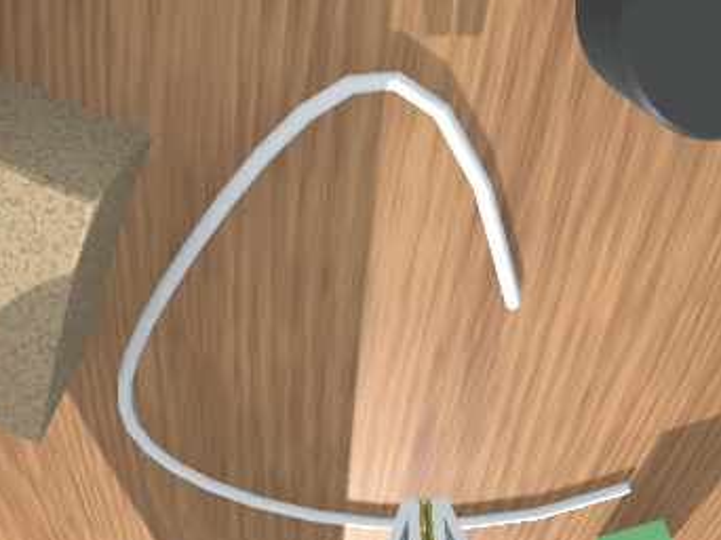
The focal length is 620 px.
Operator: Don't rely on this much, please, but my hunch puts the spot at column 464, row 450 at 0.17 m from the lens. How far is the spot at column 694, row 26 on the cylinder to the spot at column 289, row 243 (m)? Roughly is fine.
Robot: 0.1
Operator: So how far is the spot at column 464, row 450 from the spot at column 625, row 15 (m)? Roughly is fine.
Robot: 0.14
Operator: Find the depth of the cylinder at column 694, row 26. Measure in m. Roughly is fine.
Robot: 0.09
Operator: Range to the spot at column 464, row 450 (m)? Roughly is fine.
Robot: 0.19
